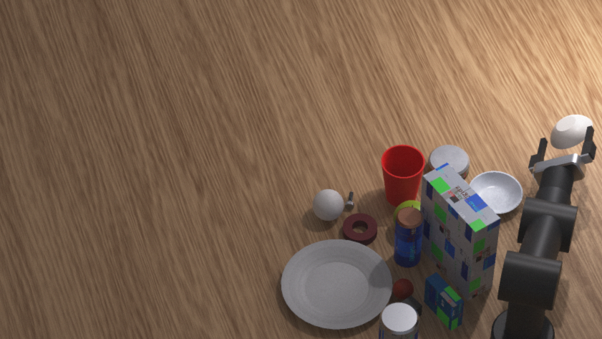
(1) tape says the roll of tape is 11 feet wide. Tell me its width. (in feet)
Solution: About 0.2 feet, going by the photo. Is 11 feet a typo?
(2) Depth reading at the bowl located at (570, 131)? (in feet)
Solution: Roughly 12.5 feet.
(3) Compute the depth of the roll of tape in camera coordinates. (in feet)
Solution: Maybe 12.5 feet.
